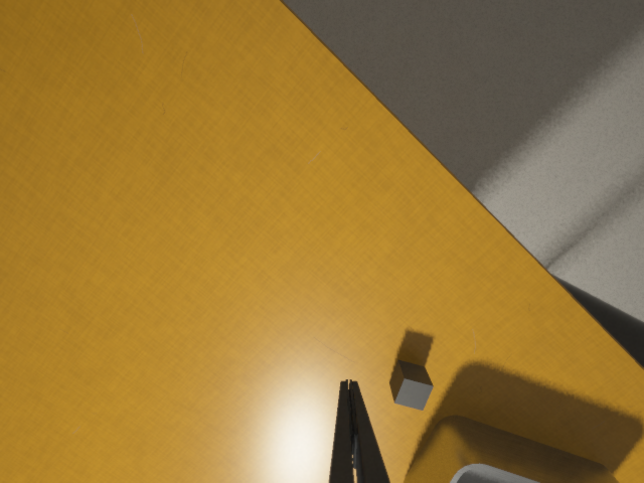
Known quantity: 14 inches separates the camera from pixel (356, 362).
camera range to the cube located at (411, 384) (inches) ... 12.7
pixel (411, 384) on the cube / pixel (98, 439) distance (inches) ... 15.5
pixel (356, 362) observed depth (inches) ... 14
